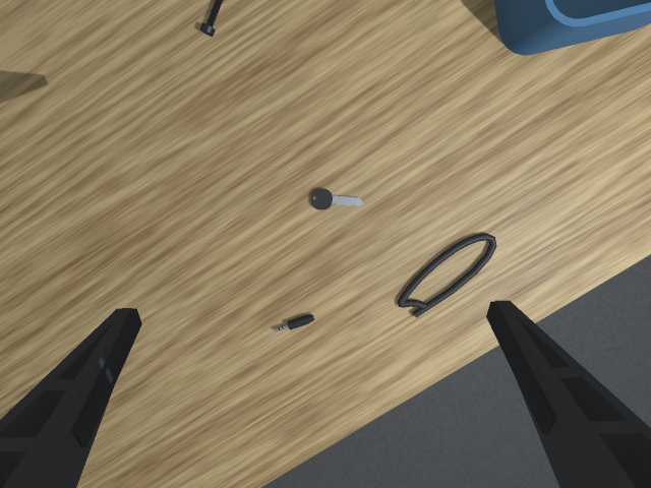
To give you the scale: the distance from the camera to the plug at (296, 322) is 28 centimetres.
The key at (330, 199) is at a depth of 27 centimetres.
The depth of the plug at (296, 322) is 28 centimetres.
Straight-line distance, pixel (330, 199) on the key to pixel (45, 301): 20 centimetres.
